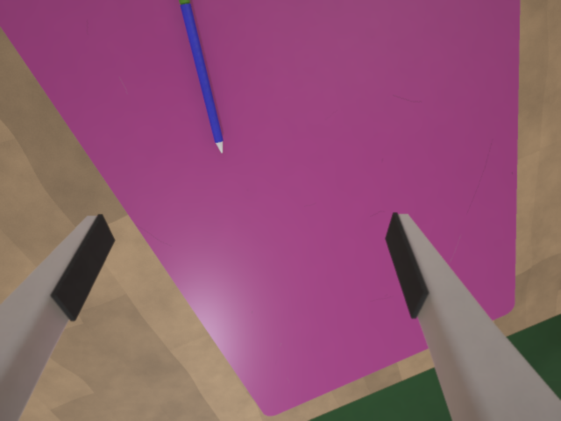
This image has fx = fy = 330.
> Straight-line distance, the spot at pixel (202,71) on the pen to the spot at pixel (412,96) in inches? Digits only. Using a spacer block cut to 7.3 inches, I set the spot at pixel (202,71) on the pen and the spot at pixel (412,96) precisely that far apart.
7.3
